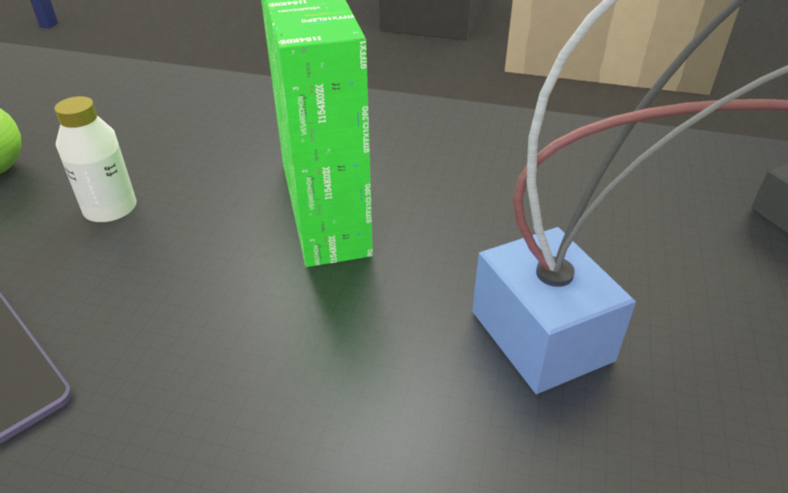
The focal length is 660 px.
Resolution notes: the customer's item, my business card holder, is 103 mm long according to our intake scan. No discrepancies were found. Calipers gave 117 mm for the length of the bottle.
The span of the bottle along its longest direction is 117 mm.
